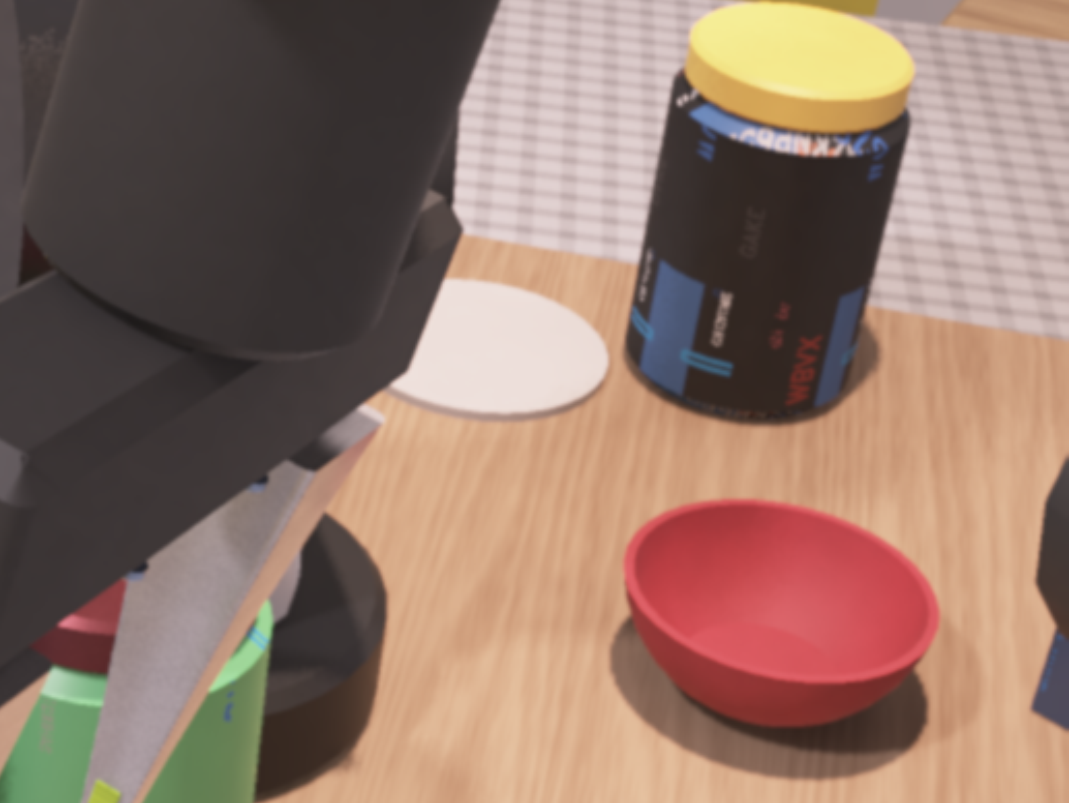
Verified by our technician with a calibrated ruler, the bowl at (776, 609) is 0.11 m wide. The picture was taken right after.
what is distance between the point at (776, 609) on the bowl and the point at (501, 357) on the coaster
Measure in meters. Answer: about 0.204 m
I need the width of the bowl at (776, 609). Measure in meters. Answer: 0.11 m
